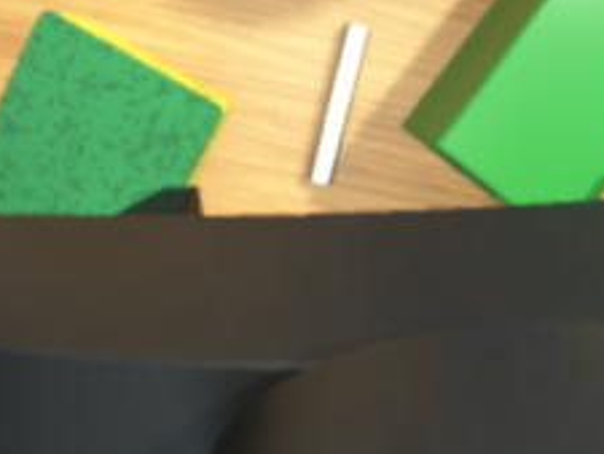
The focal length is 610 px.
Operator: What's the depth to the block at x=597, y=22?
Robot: The depth is 13.6 centimeters.
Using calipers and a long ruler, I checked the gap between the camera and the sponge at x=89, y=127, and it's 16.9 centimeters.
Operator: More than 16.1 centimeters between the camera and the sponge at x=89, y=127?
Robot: yep
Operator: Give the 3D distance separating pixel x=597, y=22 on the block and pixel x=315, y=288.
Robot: I get 12.1 centimeters.
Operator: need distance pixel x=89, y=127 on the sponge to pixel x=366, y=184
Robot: 9.6 centimeters
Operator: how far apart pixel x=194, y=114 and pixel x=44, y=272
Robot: Straight line: 8.8 centimeters.
